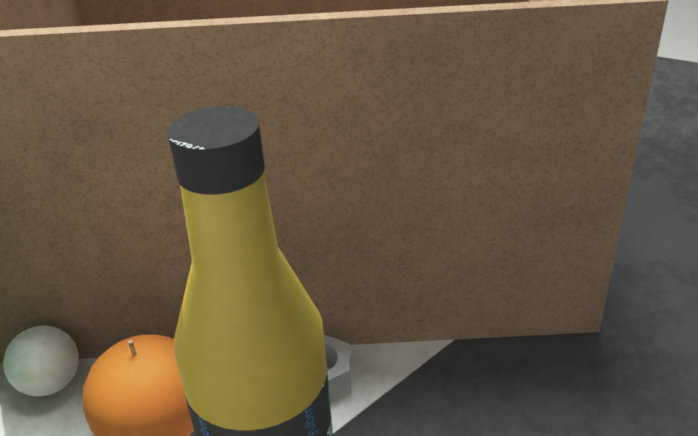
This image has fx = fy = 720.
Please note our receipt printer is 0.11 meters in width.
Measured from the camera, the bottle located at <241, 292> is 0.26 meters away.
